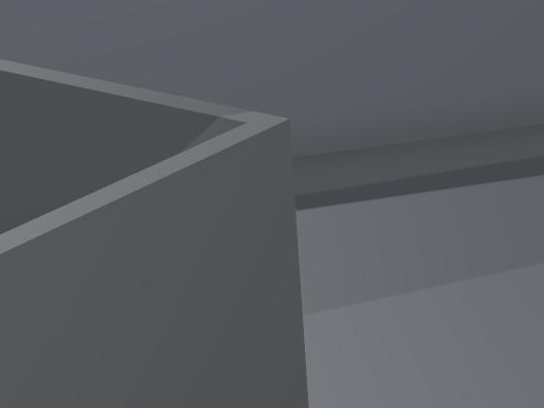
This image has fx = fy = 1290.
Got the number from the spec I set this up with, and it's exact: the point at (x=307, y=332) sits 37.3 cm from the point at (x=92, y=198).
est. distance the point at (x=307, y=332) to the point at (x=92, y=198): 37.3 cm
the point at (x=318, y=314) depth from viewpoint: 83.8 cm
